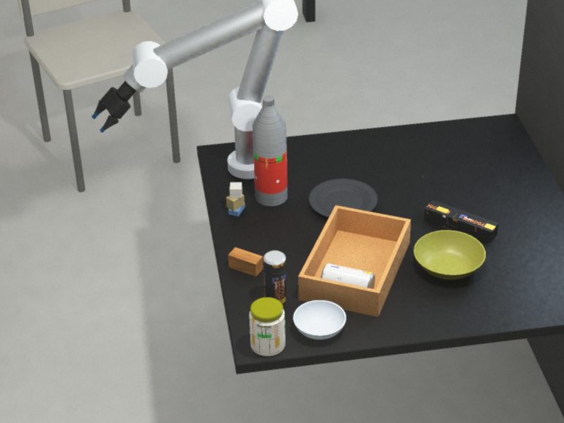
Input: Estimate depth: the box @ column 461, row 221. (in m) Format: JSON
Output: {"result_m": 3.11}
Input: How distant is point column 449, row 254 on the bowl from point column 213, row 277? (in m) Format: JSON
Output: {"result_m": 1.15}
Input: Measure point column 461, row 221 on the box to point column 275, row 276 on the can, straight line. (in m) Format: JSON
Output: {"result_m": 0.55}
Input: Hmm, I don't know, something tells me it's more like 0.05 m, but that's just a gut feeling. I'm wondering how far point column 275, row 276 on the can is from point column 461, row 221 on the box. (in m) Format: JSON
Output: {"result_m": 0.55}
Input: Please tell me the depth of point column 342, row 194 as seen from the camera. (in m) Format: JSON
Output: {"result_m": 3.27}
